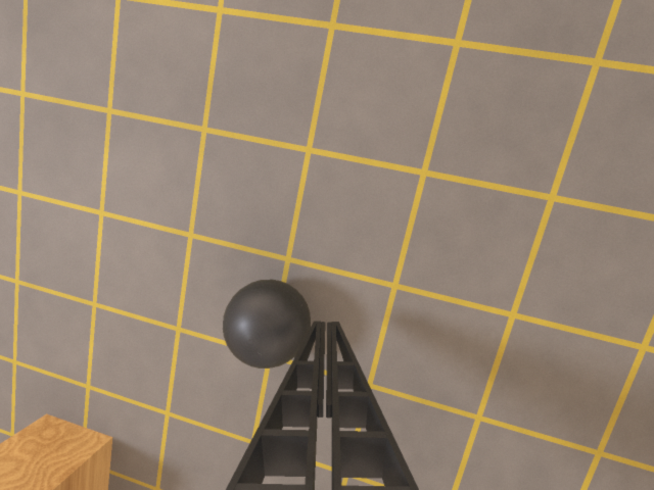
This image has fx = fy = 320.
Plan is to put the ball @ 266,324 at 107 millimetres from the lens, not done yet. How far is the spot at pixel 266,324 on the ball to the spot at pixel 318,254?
Around 48 millimetres.
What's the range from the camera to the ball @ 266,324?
134 millimetres or so.
